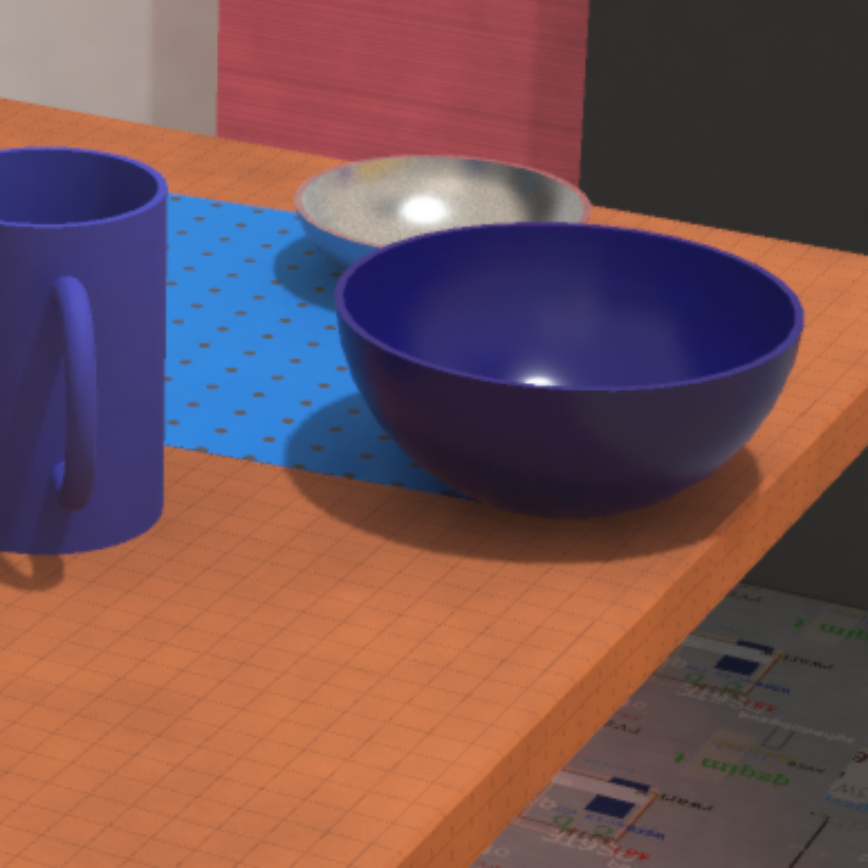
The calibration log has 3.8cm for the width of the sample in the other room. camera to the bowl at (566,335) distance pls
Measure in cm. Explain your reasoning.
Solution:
Actual size ≈ 14.4 cm
Edge pixels: (346, 356), (783, 385)
Size in pixels = √((783 − 346)² + (385 − 356)²) = 438 px
Focal length ≈ 3840 px
Distance = focal length × actual size / size in pixels = 3840 × 14.4 / 438 = 126.2 cm
